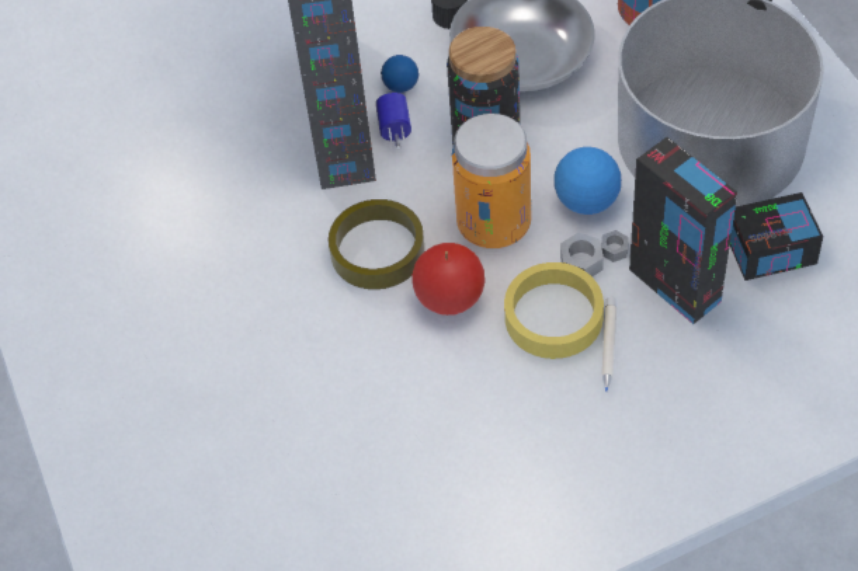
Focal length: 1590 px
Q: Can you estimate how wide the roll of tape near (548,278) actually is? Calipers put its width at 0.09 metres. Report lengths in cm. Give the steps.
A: Actual size = 9.0 cm (from the question)
So the width is 9.0 cm.
